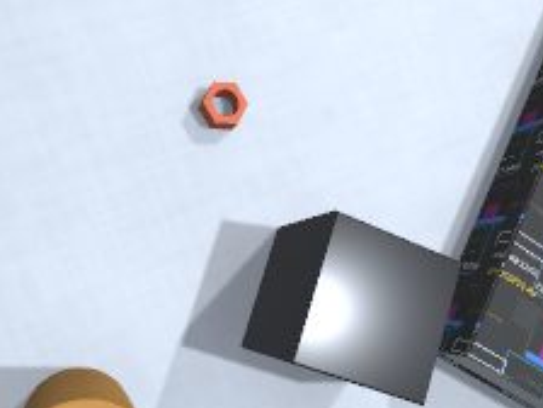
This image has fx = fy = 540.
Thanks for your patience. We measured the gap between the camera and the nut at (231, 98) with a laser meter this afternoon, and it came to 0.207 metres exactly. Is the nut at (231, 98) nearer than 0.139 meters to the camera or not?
no
